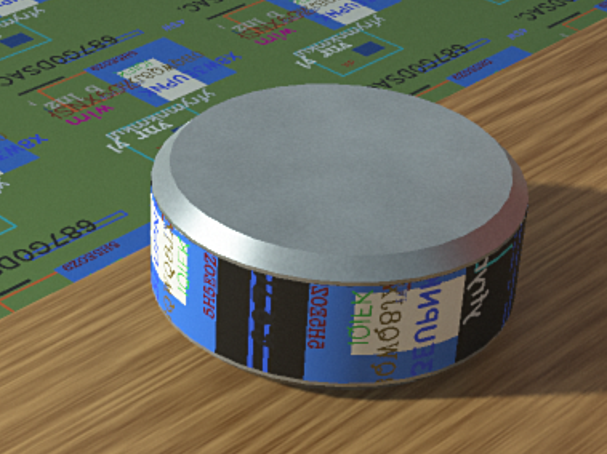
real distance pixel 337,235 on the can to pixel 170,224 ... 0.04 m.
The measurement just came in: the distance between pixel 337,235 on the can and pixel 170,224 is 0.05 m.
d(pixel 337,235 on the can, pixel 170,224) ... 0.05 m.
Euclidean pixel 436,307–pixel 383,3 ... 2.59 m.
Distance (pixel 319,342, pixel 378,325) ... 0.02 m.
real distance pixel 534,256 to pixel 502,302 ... 0.06 m.
